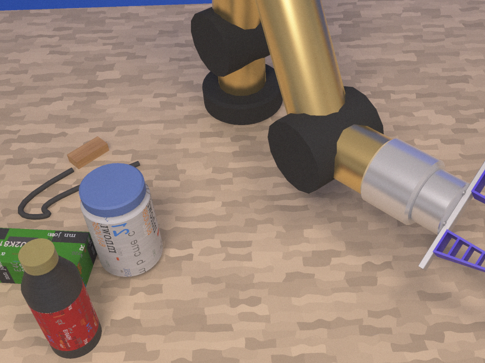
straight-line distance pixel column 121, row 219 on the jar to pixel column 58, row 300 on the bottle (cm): 10
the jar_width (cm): 6.7
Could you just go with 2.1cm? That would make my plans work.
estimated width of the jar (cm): 6.7
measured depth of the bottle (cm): 54.6
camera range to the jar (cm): 61
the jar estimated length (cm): 12.3
